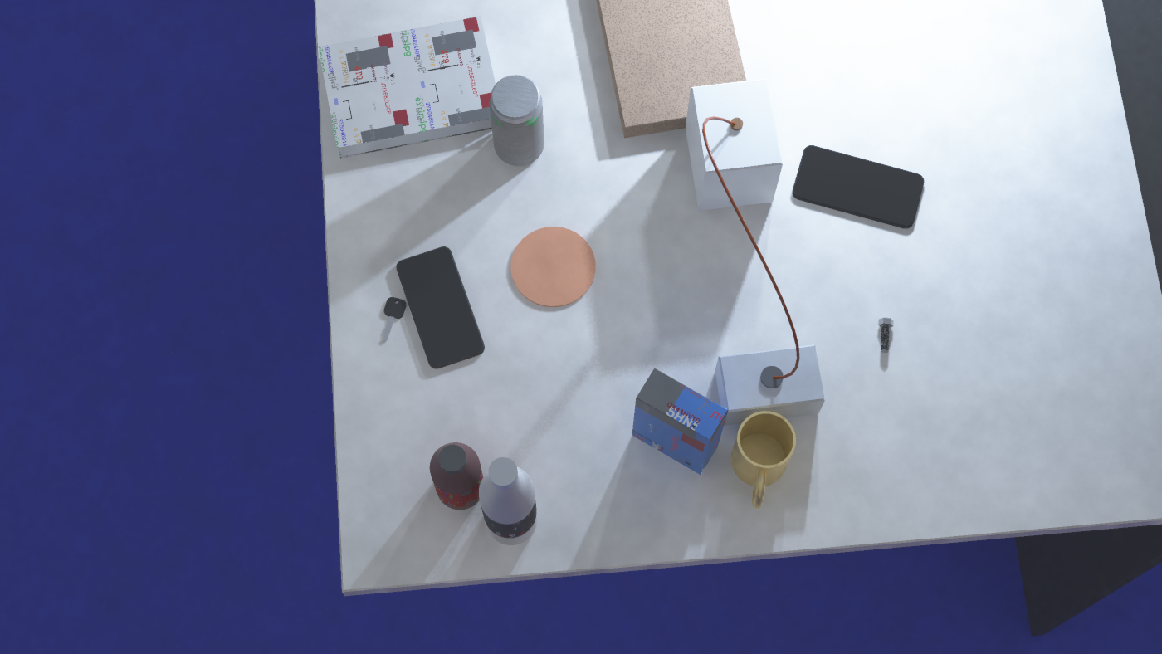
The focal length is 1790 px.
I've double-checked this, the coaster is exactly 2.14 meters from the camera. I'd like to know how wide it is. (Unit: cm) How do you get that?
Distance from the camera: about 214.0 cm, as given
Endpoints: (510, 266), (595, 266)
Span in the image = 595 - 510 = 85 px
Actual span = distance from the camera * span in the image / focal length = 214.0 * 85 / 1790 = 10.2 cm
